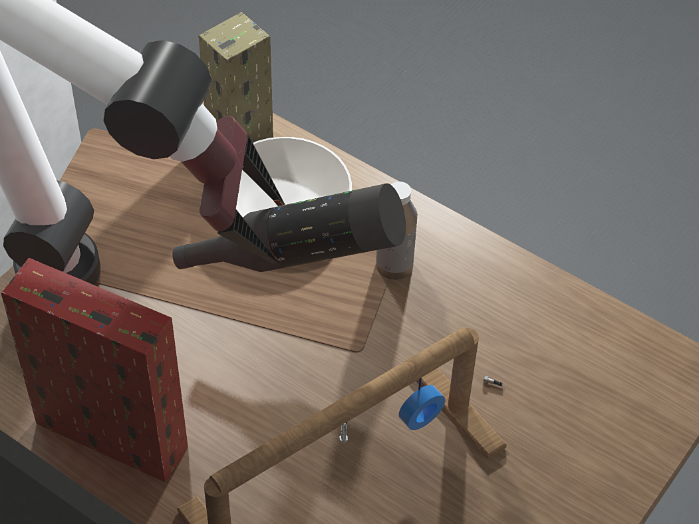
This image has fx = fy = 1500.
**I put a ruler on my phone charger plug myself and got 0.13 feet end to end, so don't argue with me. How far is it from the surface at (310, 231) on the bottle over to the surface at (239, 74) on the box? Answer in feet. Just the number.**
1.2

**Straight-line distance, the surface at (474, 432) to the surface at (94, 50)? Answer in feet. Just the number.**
2.3

